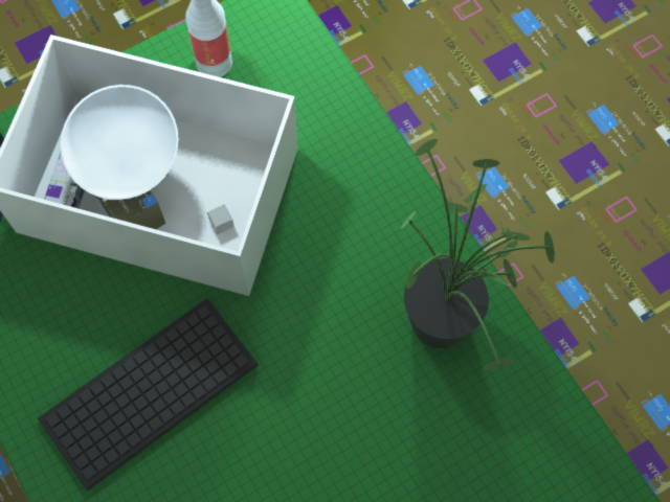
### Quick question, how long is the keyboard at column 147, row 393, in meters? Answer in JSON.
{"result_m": 0.3}

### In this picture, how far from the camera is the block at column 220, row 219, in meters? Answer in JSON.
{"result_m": 1.66}

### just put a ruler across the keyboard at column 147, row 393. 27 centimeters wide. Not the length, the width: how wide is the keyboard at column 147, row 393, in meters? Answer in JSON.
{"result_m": 0.27}

